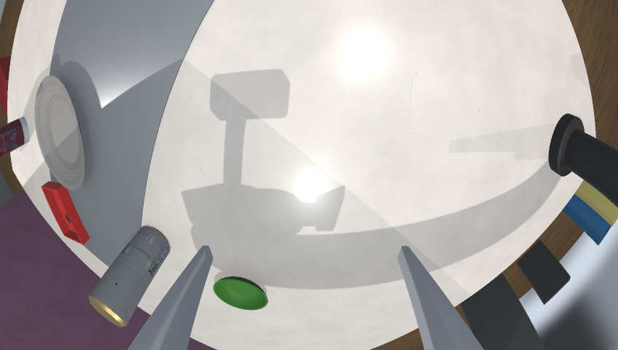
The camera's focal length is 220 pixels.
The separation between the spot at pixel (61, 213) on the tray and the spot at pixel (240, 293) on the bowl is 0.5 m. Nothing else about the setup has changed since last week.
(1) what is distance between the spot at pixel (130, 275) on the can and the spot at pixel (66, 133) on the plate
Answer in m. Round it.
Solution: about 0.27 m
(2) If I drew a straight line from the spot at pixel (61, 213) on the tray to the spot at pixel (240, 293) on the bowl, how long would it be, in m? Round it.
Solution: 0.5 m
